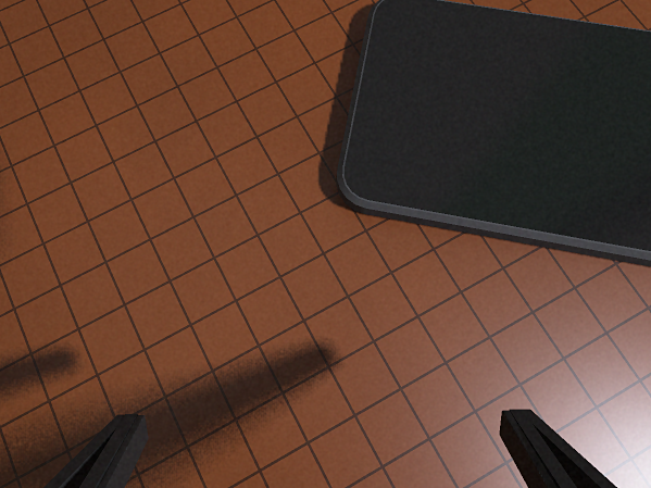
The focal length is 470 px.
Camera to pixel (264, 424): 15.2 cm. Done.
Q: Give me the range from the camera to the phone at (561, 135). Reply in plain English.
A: That's 16.9 cm.
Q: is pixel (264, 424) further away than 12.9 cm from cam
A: yep
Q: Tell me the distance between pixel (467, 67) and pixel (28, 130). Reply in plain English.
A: I get 16.8 cm.
